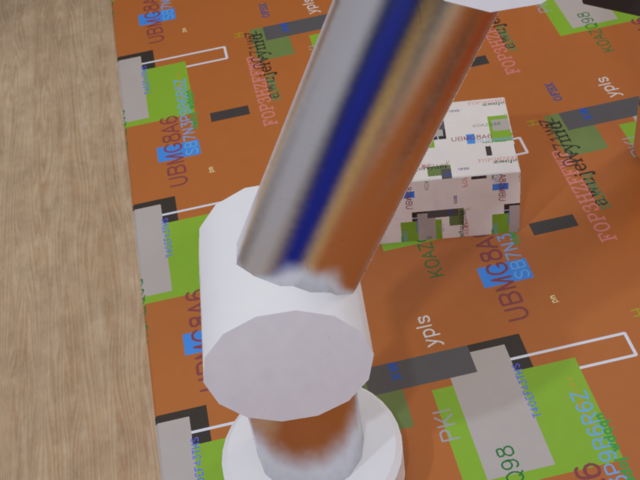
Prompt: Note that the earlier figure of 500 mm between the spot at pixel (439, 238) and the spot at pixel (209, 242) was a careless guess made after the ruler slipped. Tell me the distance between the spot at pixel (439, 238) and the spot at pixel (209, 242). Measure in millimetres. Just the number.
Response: 304

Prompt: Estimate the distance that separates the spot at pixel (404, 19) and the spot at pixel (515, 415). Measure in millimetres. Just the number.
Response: 368

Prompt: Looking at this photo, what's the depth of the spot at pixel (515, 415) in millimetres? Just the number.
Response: 722

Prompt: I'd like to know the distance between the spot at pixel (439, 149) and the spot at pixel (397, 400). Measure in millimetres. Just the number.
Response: 203

